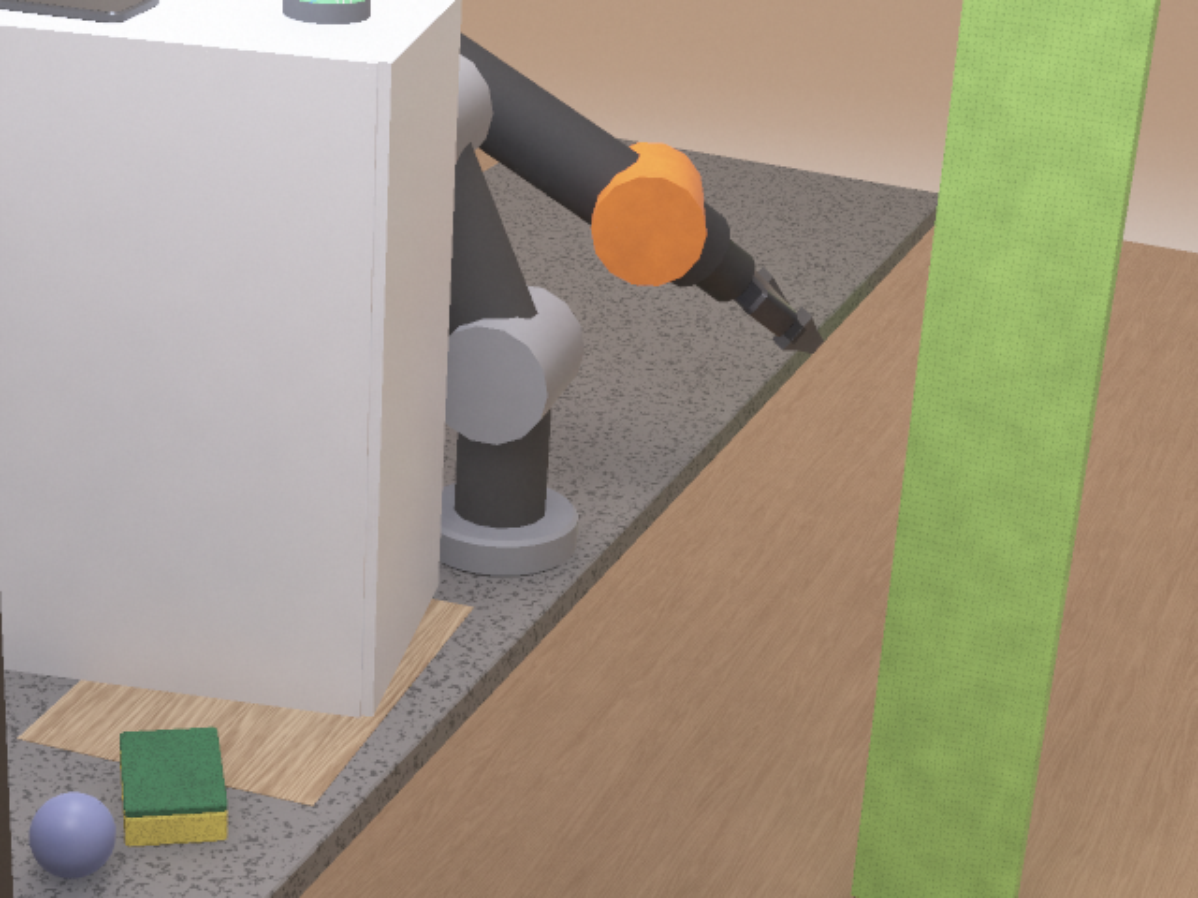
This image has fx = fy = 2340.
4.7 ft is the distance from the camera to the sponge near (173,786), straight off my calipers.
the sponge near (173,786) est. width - 0.2 ft.
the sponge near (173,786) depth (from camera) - 4.7 ft.
